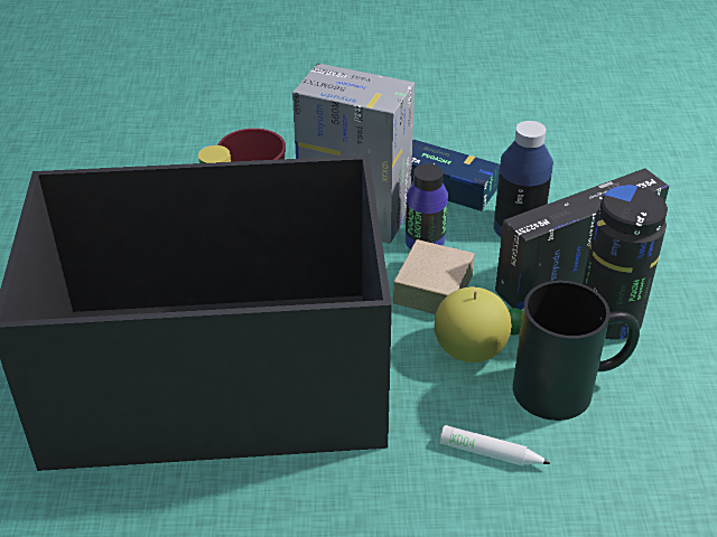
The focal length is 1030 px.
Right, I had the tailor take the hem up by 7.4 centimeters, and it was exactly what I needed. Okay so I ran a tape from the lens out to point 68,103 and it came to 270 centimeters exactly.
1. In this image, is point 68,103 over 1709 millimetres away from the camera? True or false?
true
